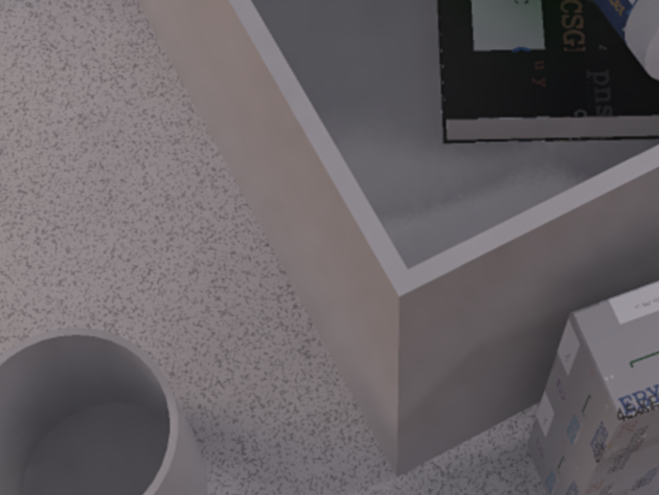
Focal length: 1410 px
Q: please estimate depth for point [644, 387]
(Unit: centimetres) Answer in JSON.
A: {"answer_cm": 45.5}
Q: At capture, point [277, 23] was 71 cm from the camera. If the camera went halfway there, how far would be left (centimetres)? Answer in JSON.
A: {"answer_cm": 35.5}
